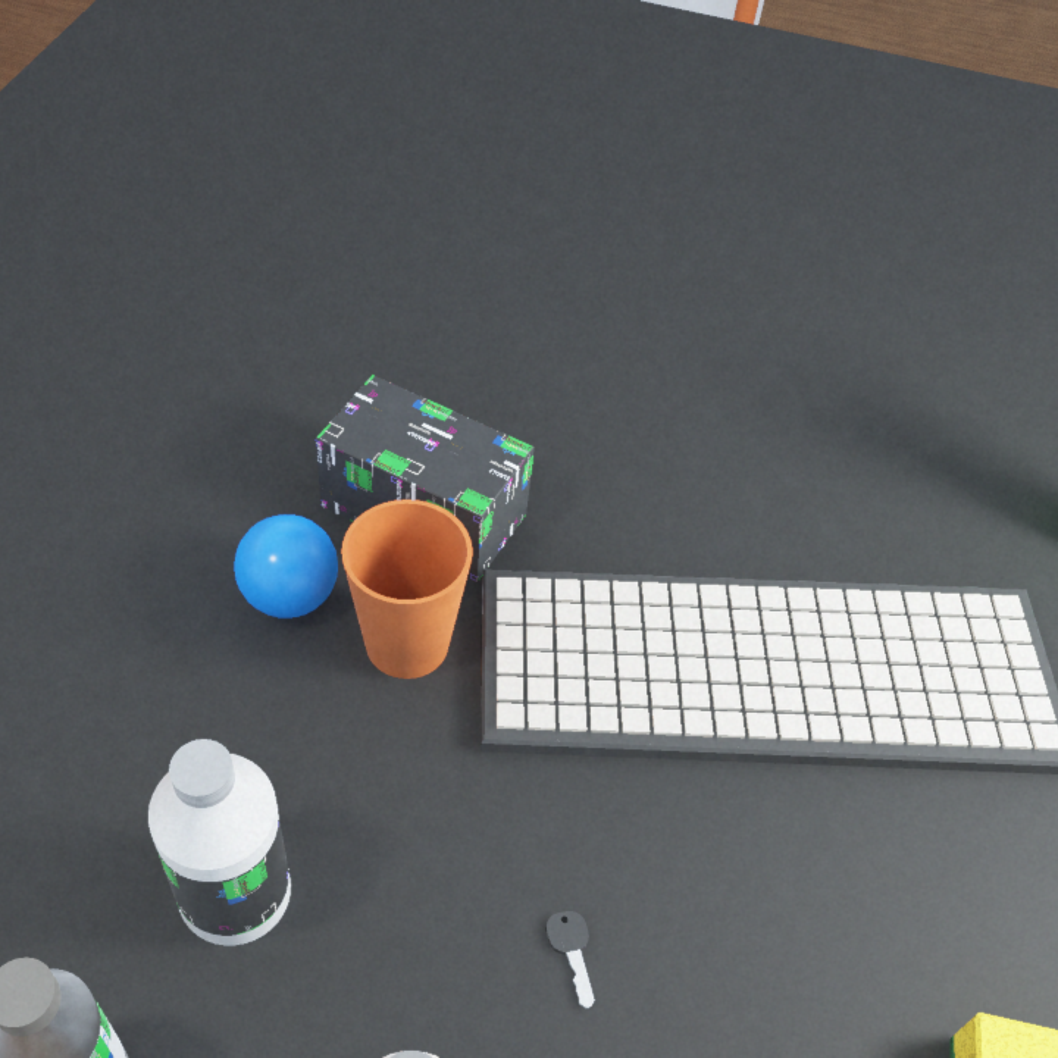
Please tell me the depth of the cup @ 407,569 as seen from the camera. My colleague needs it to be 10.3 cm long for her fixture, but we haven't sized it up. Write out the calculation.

Actual size: about 11.4 cm
Edges: (407, 500), (407, 678)
Size in the image = 678 - 500 = 178 px
Focal length: about 1270 px
Distance = focal length * actual size / size in the image = 1270 * 11.4 / 178 = 81.3 cm
